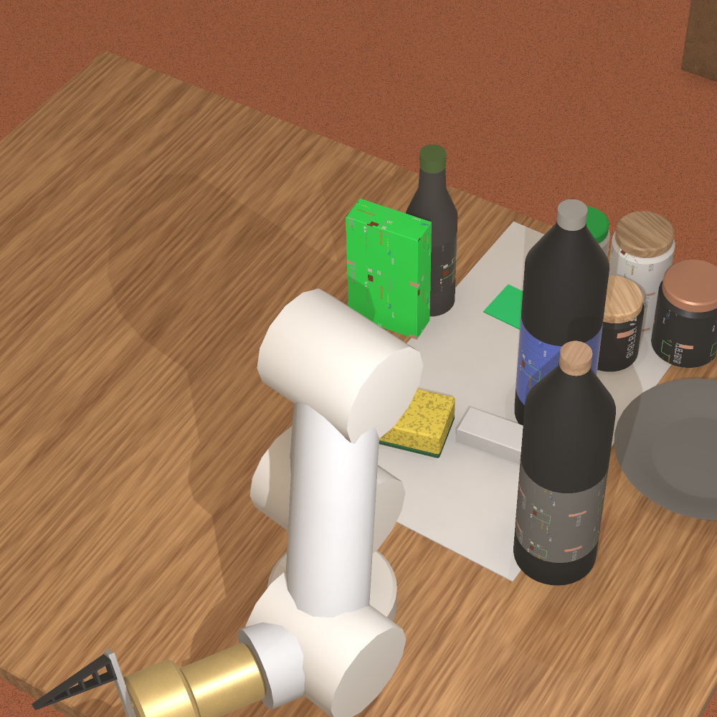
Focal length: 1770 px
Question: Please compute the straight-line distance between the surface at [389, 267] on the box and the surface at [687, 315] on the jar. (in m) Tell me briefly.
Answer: Roughly 0.34 metres.

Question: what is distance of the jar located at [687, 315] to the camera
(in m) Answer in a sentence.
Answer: The jar located at [687, 315] sits about 1.99 metres away.

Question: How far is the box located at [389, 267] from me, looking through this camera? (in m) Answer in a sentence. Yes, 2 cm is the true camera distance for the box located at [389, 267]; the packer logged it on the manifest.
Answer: 2 cm can't be right. It looks like about 2.03 metres.

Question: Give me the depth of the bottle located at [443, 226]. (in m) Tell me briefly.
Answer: Depth: 2.02 metres.

